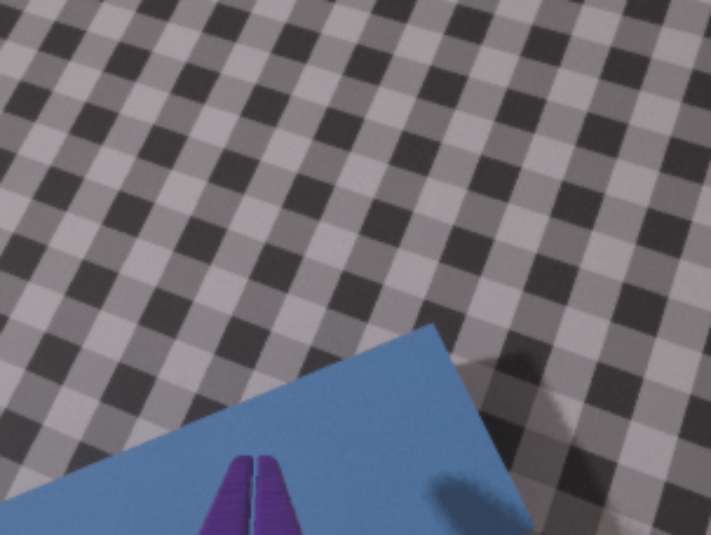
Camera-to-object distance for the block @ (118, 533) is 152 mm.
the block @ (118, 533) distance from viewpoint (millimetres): 152
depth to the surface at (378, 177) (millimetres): 205
